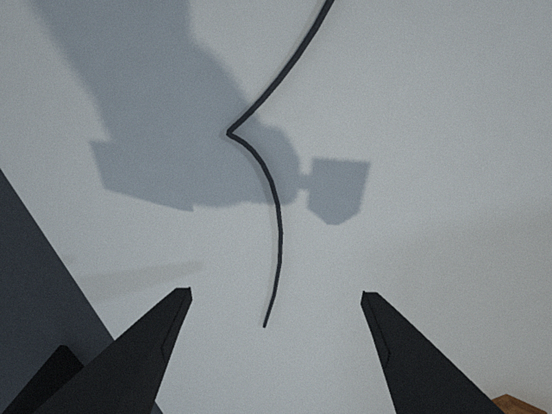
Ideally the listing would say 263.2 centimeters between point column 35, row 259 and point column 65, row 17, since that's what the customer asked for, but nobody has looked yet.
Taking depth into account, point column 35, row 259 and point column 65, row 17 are 207.5 centimeters apart.
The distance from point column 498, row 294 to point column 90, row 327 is 251.6 centimeters.
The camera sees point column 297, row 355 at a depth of 29.9 centimeters.
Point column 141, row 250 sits 24.2 centimeters from the camera.
